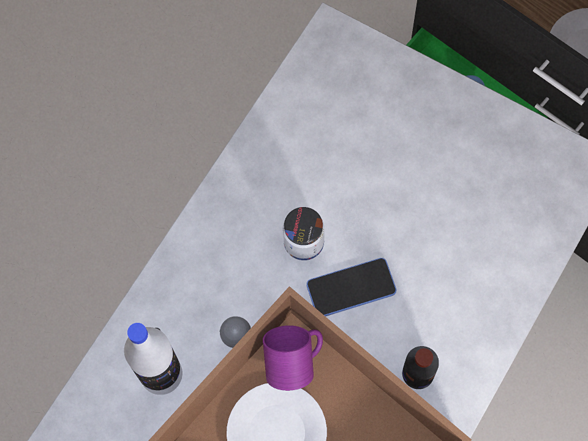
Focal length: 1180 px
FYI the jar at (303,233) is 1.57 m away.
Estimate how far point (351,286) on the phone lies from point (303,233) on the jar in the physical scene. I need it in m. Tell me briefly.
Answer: It comes to 0.11 meters.
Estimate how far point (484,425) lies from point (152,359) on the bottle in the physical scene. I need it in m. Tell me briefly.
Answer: Straight line: 0.9 meters.
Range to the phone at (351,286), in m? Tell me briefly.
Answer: Depth: 1.61 meters.
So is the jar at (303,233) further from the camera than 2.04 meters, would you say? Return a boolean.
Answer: false
